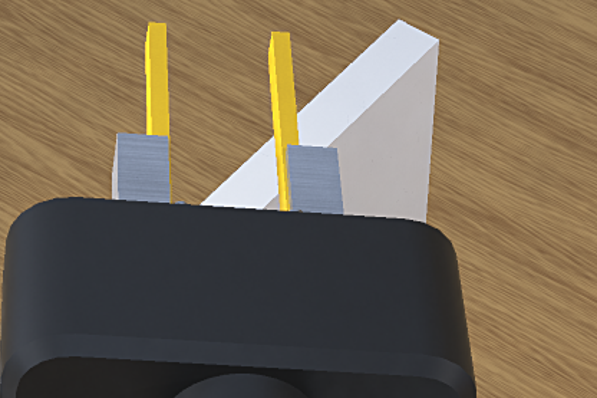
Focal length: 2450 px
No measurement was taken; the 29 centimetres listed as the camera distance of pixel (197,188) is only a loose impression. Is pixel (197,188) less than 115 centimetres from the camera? No.
